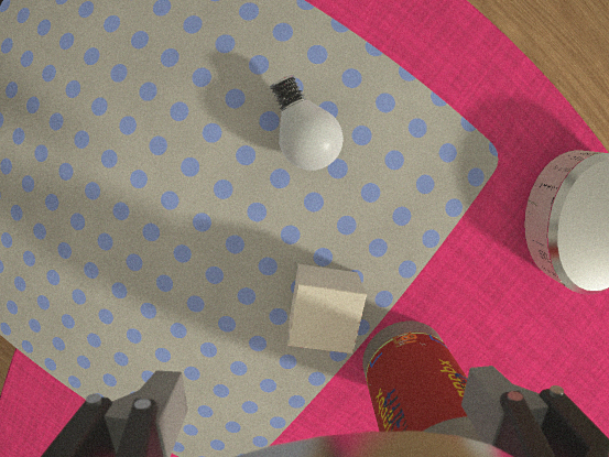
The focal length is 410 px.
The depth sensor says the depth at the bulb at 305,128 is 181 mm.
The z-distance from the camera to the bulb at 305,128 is 181 mm.
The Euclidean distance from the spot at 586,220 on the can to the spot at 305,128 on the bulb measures 161 mm.
